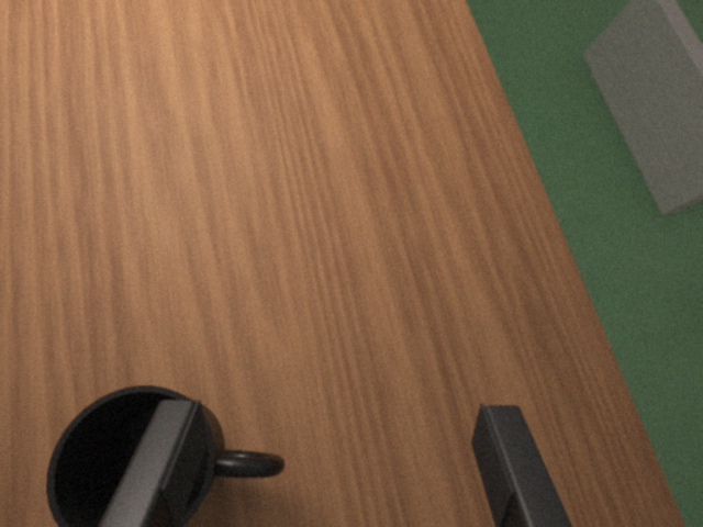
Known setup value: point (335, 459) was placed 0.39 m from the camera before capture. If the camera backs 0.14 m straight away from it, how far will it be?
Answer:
0.53 m
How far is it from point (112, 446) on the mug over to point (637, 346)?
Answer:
roughly 1.91 m
